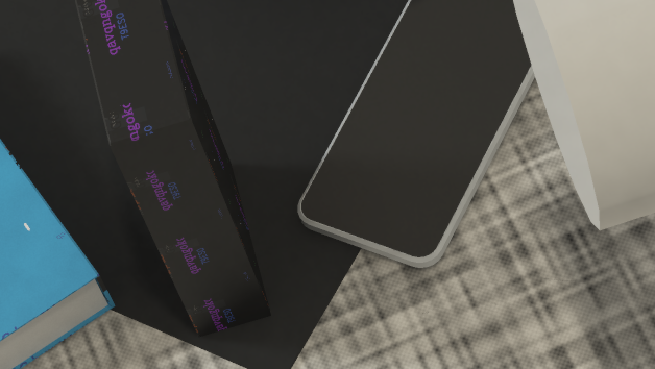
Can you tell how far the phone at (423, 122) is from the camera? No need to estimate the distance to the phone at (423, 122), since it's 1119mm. 1119mm
